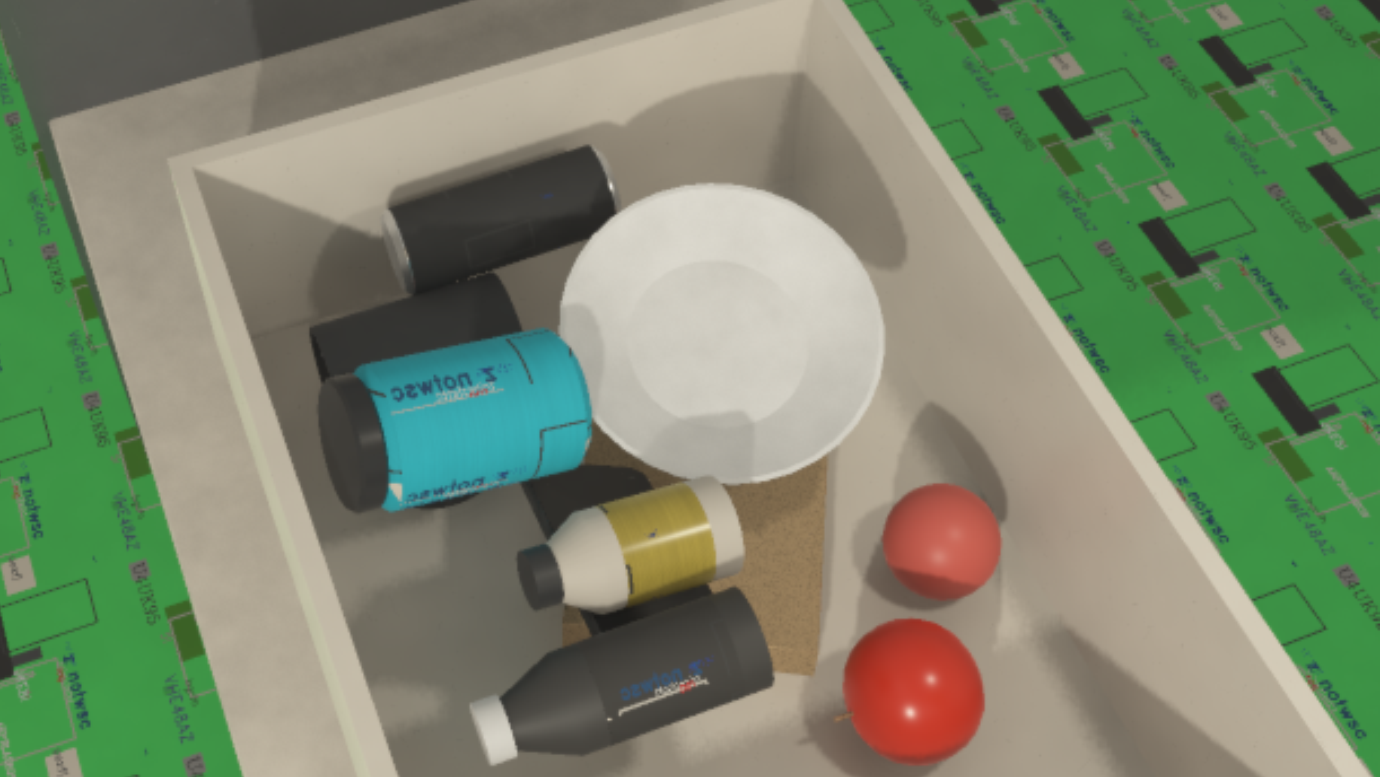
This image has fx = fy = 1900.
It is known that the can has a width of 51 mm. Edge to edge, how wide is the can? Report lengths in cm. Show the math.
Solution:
Physical size ≈ 5.1 cm (given)
So the width is 5.1 cm.
